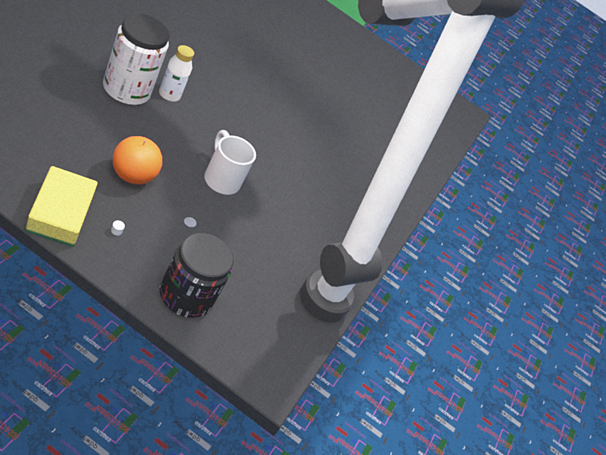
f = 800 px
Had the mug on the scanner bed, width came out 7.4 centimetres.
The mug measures 7.4 centimetres across.
